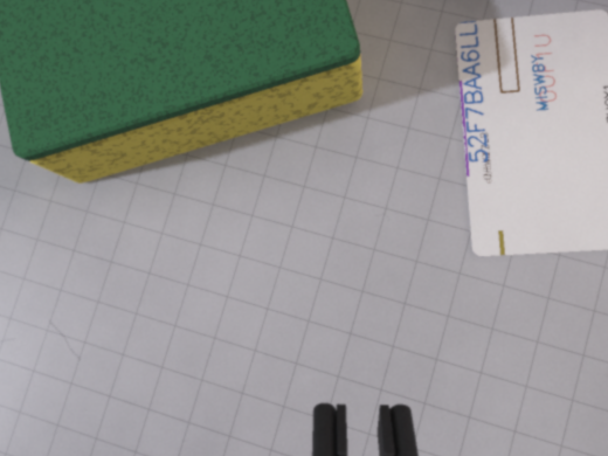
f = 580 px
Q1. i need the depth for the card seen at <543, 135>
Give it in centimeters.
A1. 20.2 cm.

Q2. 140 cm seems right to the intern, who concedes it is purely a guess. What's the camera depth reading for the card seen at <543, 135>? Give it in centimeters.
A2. 20.2 cm.

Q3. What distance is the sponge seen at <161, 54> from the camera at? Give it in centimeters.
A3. 18.2 cm.

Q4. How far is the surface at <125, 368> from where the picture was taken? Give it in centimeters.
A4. 20.9 cm.

